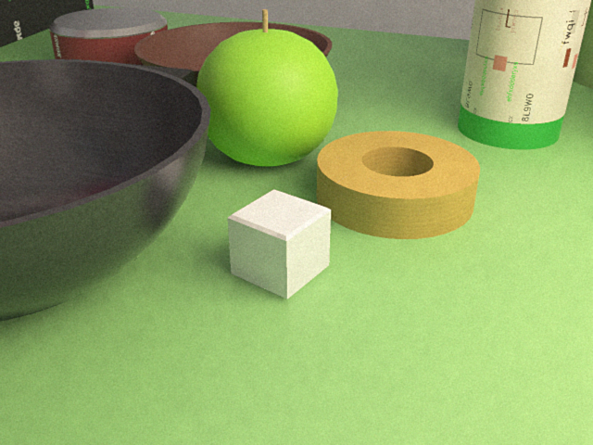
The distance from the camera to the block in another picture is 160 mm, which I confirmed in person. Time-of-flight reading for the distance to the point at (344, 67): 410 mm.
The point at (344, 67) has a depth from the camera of 410 mm.
